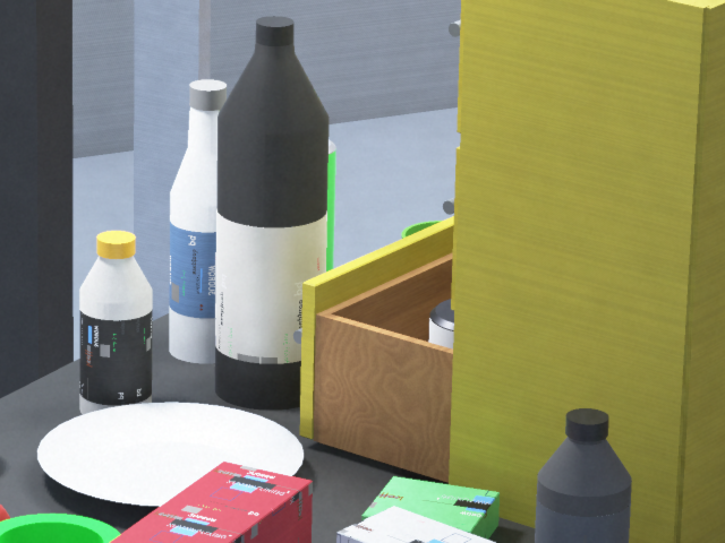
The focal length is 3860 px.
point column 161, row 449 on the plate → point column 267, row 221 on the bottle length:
20 centimeters
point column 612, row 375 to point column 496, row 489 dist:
15 centimeters
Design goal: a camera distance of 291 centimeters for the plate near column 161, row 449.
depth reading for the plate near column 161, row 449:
300 centimeters
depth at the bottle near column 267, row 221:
303 centimeters
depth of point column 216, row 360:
311 centimeters
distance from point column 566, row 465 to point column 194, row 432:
43 centimeters
